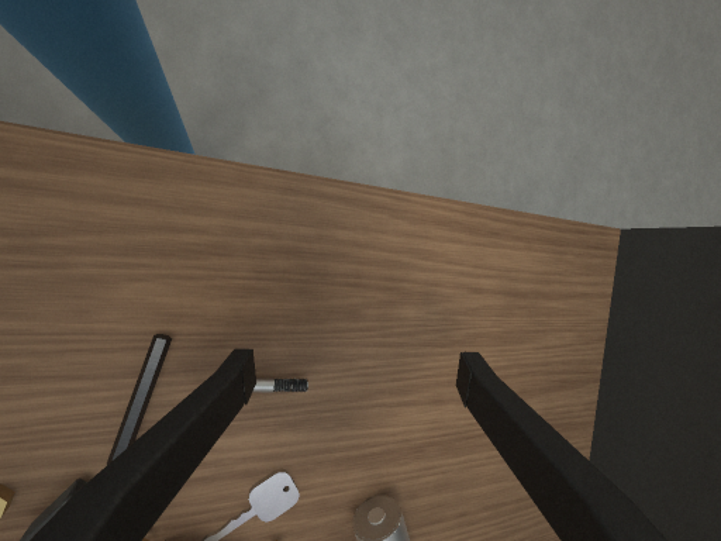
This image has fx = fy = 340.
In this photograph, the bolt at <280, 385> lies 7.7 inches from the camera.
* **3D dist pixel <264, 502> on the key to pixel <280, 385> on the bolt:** 2.9 inches
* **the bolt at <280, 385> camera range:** 7.7 inches
